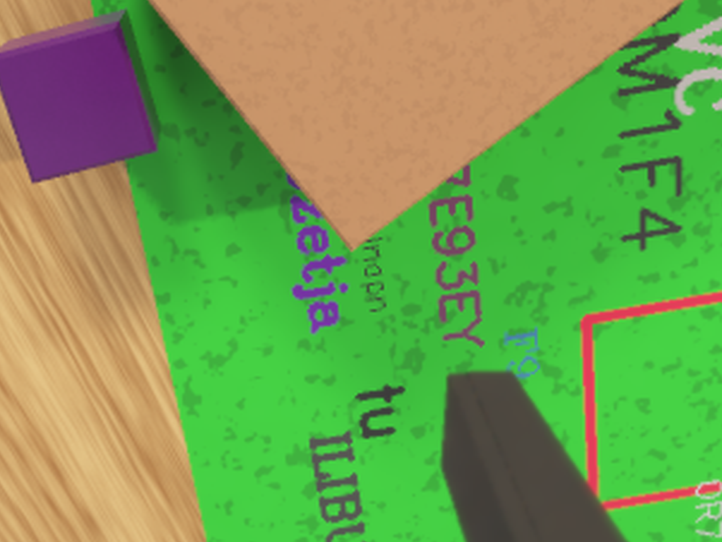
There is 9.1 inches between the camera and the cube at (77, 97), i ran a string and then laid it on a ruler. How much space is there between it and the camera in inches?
9.1 inches
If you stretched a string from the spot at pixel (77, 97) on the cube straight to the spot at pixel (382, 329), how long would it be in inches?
about 4.5 inches
